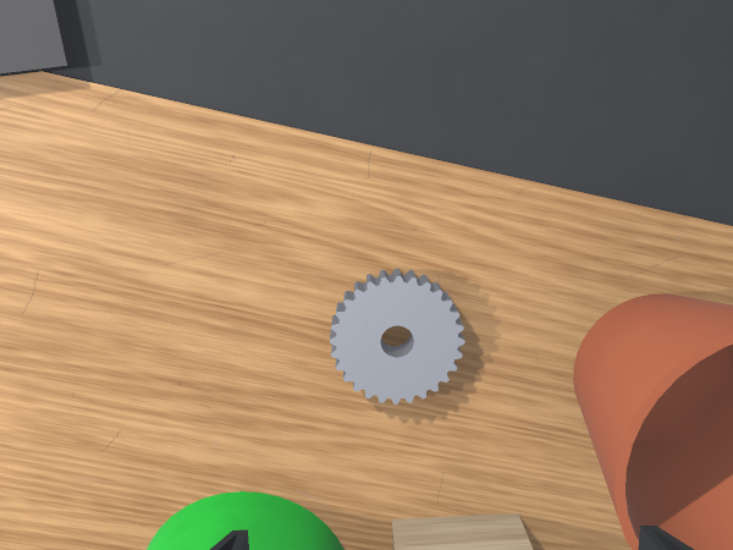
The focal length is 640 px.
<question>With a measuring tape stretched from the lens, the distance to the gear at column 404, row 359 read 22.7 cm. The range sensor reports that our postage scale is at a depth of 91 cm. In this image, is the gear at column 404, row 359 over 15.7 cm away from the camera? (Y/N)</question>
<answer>Y</answer>
